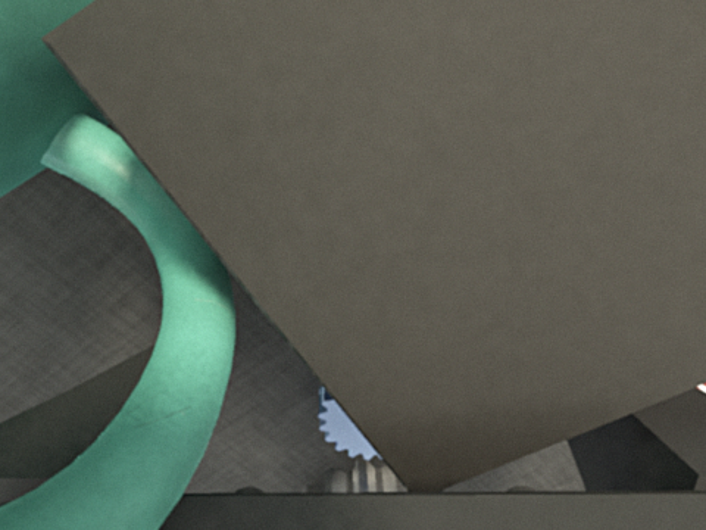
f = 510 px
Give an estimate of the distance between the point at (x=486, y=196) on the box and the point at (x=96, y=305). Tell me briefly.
About 109 millimeters apart.
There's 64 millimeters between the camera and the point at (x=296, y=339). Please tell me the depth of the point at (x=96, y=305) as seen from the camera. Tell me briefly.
129 millimeters.
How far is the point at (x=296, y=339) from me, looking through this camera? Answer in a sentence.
The camera is 64 millimeters from the point at (x=296, y=339).
